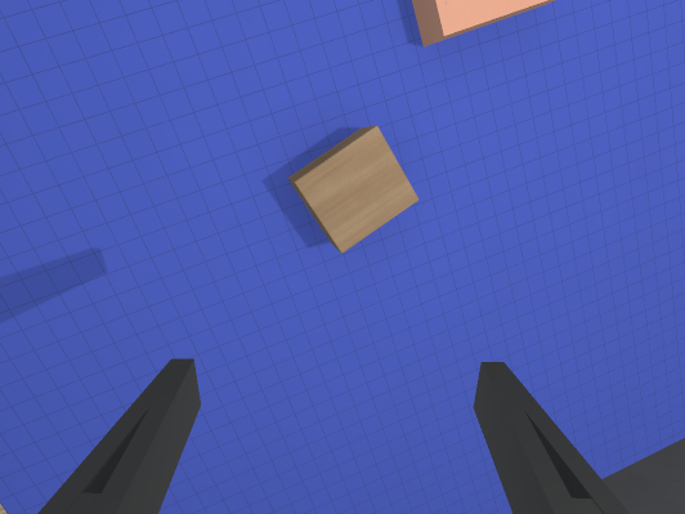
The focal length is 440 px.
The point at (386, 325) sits 11.4 in from the camera.
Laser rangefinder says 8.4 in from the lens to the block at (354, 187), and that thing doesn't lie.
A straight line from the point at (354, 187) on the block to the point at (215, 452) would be 7 in long.
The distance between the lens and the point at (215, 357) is 9.7 in.
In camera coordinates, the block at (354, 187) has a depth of 8.4 in.
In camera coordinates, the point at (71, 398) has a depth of 9.2 in.
